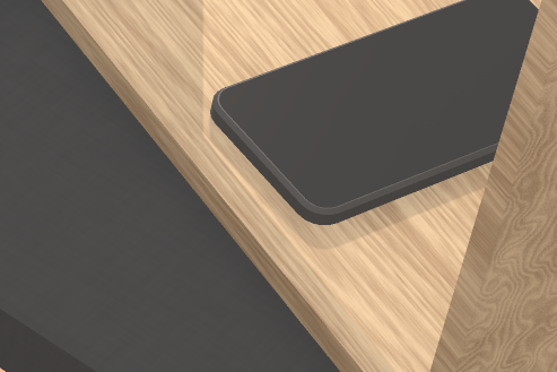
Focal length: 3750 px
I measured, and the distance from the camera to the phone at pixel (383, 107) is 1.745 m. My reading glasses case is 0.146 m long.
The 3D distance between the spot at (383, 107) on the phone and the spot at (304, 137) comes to 0.046 m.
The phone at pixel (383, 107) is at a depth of 1.745 m.
